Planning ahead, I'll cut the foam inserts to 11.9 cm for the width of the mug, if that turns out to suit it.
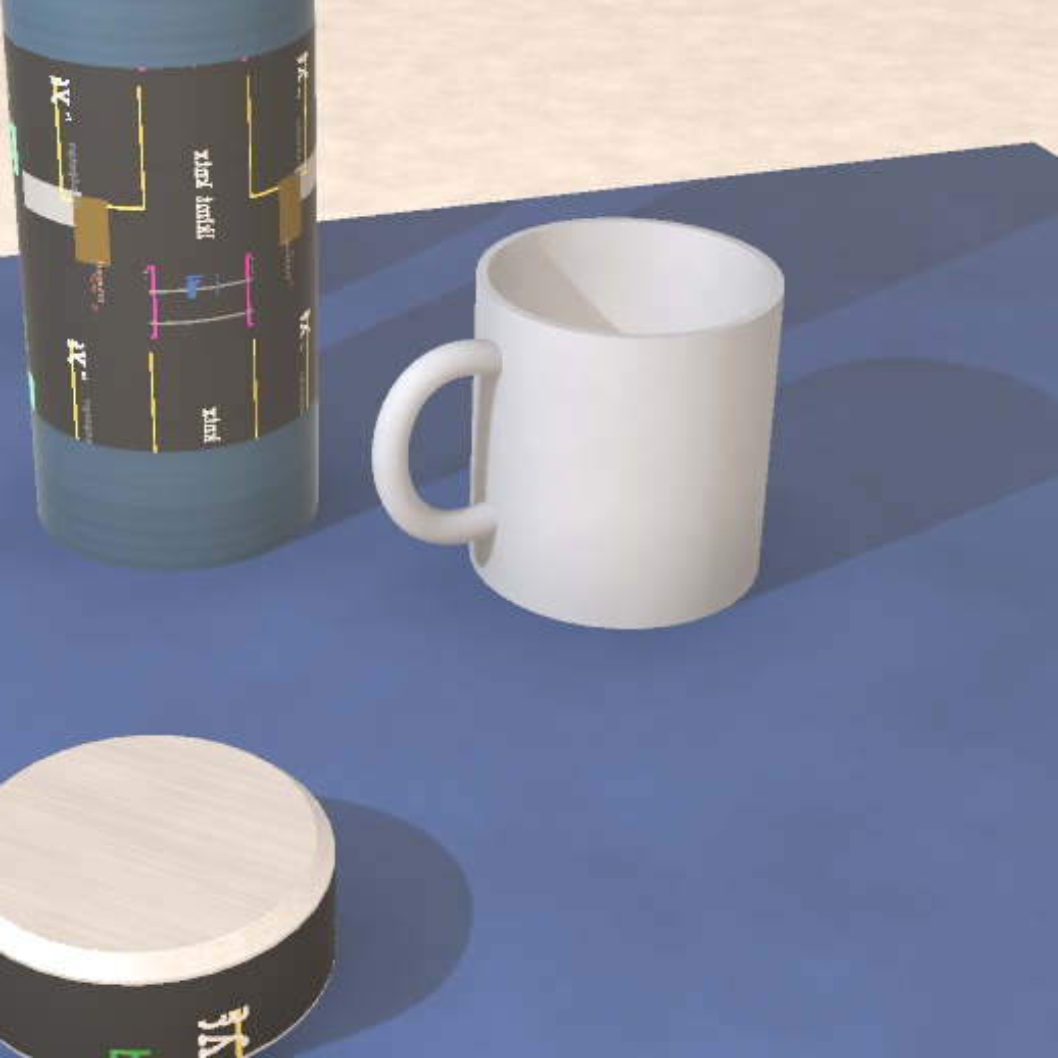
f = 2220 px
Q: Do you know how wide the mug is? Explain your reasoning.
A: Depth ≈ 61.4 cm
Opposite edges: (385, 400), (769, 436)
Size in pixels = √((769 - 385)² + (436 - 400)²) = 386 px
Real size = depth × size in pixels / focal length = 61.4 × 386 / 2220 = 10.7 cm
